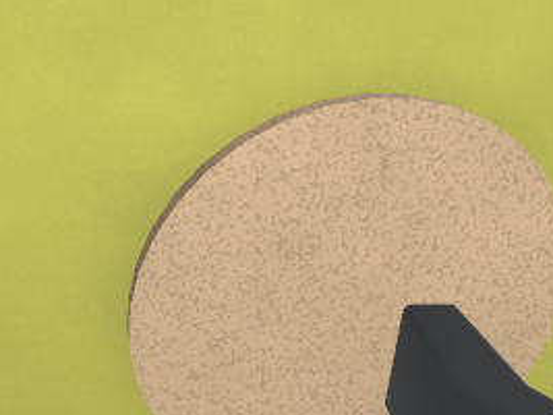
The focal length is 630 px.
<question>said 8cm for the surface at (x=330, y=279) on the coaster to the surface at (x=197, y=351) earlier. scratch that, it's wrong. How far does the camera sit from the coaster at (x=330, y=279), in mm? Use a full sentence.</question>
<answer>The coaster at (x=330, y=279) sits 142 mm from the camera.</answer>
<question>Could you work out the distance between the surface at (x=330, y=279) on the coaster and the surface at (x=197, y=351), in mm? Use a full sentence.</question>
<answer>The distance from the surface at (x=330, y=279) on the coaster to the surface at (x=197, y=351) is 33 mm.</answer>
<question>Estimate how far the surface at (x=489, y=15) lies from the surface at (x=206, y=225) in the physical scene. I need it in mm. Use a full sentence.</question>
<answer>Going straight from the surface at (x=206, y=225) to the surface at (x=489, y=15) covers 69 mm.</answer>
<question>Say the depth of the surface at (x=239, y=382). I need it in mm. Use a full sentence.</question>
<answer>The camera sees the surface at (x=239, y=382) at a depth of 147 mm.</answer>
